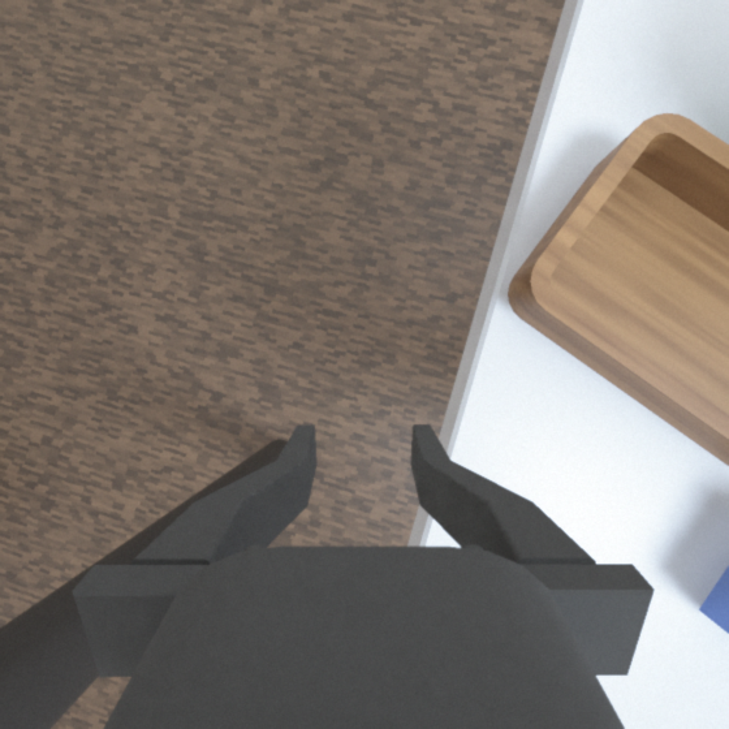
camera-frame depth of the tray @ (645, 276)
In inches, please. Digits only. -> 5.7
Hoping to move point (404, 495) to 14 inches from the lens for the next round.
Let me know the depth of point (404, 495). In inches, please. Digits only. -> 38.6
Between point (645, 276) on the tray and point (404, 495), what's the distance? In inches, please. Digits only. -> 36.3
